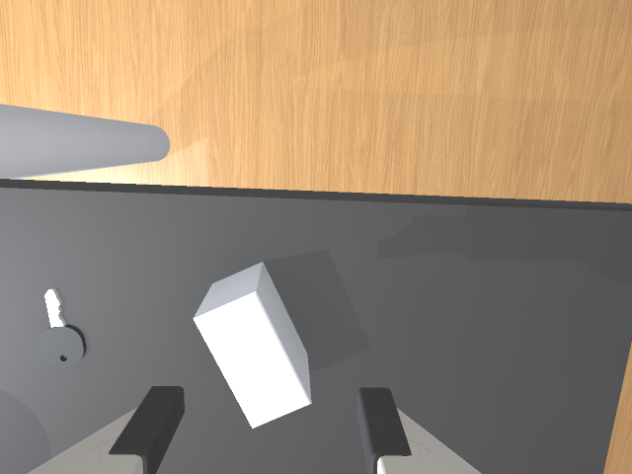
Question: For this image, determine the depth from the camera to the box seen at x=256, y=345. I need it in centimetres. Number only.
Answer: 20

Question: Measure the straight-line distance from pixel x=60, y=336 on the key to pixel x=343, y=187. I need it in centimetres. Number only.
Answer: 92

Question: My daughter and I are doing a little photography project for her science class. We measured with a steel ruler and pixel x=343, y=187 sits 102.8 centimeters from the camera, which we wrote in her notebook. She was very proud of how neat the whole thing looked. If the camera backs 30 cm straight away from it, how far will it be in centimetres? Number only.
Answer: 132.8

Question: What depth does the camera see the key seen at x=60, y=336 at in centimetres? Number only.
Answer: 22.5

